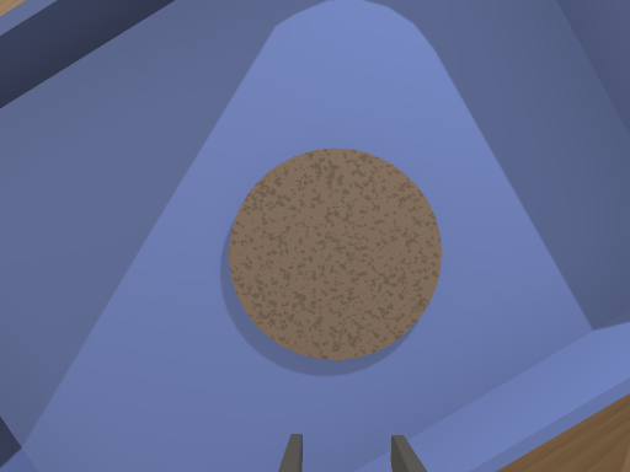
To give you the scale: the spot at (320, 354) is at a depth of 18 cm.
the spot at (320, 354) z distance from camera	18 cm.
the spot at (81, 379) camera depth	18 cm.
